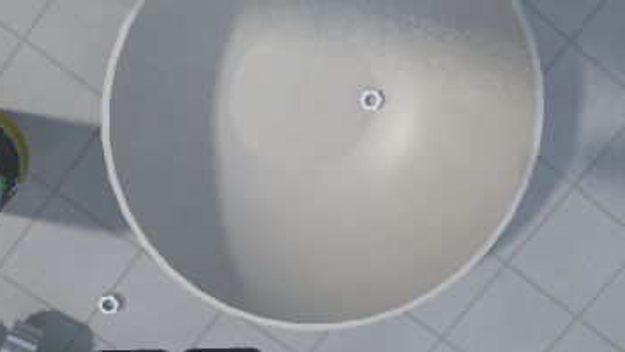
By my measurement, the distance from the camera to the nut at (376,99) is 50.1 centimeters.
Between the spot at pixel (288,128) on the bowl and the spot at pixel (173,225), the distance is 10.9 centimeters.
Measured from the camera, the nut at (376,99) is 50.1 centimeters away.
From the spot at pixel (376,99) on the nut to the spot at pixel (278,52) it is 7.6 centimeters.
